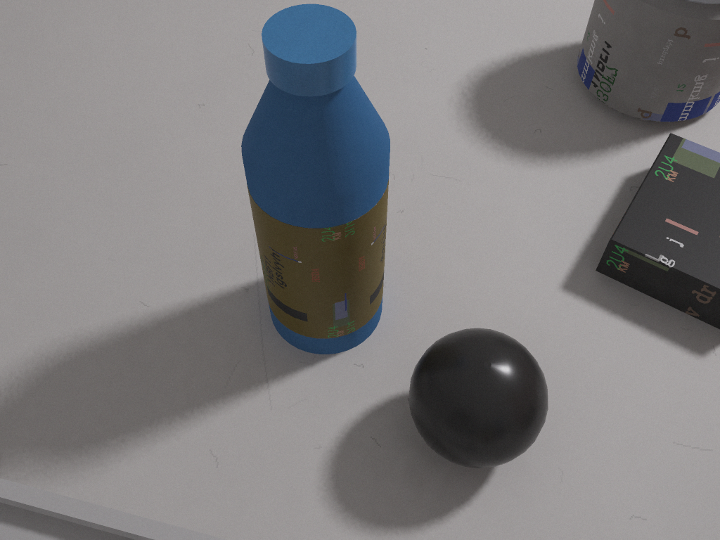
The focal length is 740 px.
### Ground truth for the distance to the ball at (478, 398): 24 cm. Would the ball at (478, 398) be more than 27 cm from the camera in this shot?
No.

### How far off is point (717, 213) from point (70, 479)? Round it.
I get 28 cm.

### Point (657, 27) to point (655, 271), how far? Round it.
Straight line: 11 cm.

